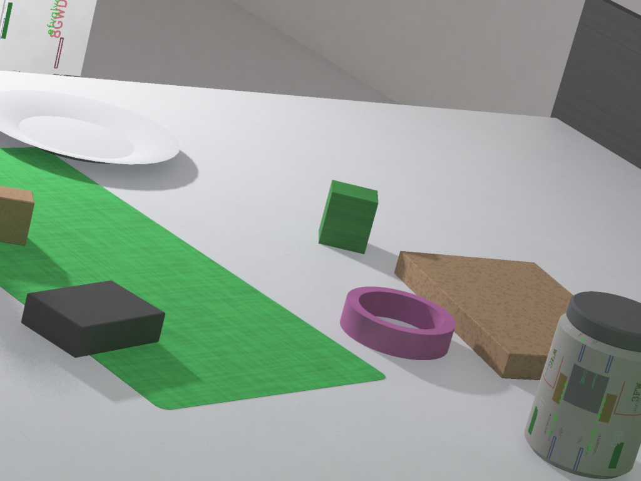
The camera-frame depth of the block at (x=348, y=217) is 6.1 feet.
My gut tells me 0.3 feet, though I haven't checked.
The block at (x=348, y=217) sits 6.1 feet from the camera.
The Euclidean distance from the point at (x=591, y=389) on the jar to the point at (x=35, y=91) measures 2.6 feet.
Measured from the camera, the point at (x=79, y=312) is 4.9 feet away.
